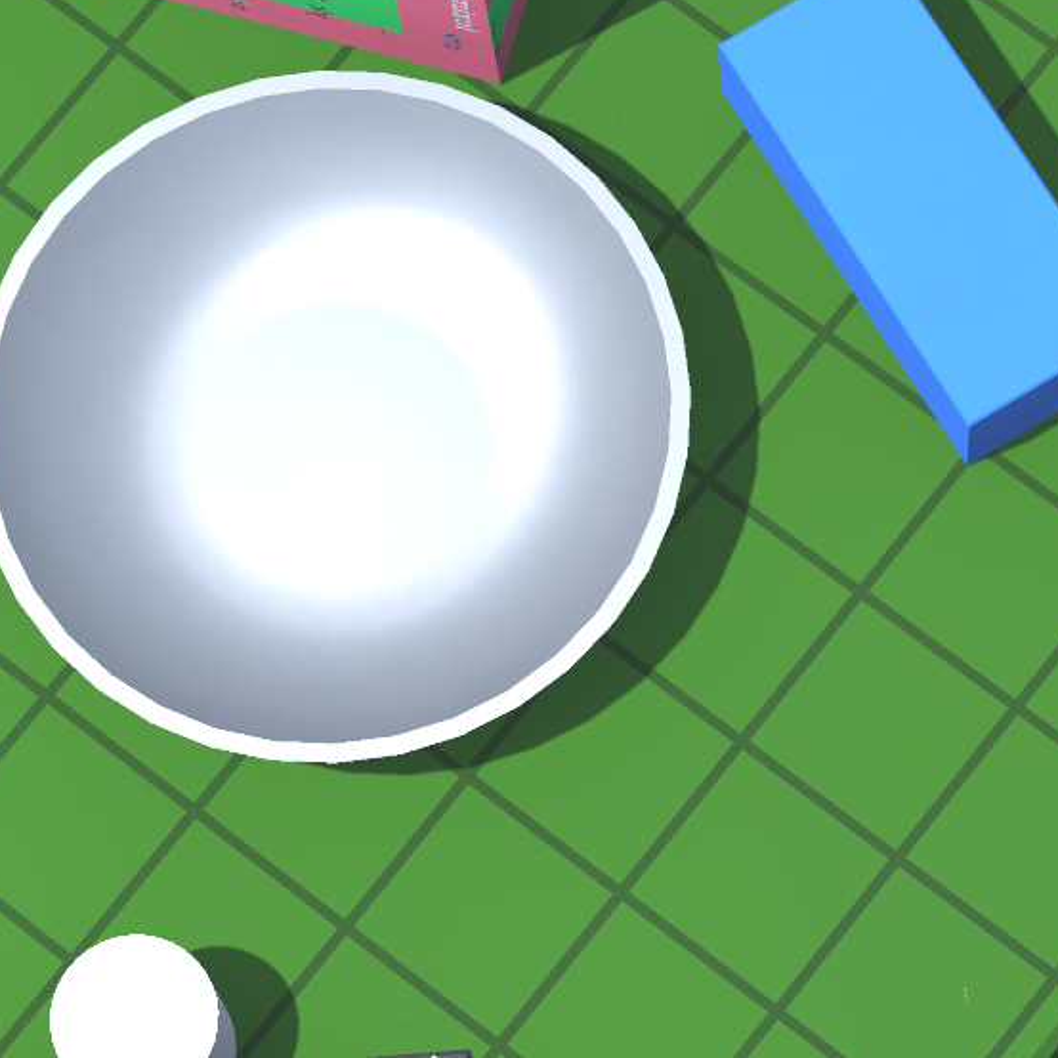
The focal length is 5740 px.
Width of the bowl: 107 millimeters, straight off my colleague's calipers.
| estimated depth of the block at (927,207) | 853 millimeters |
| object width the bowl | 107 millimeters |
